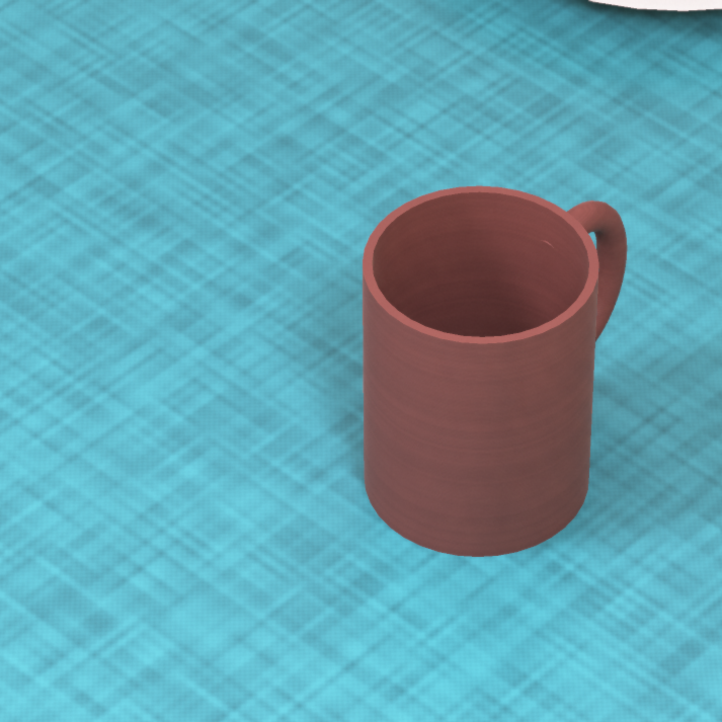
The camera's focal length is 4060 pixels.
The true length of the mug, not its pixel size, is 0.12 meters.
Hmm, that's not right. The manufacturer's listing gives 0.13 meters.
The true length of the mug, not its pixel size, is 0.13 meters.
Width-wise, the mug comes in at 0.08 meters.
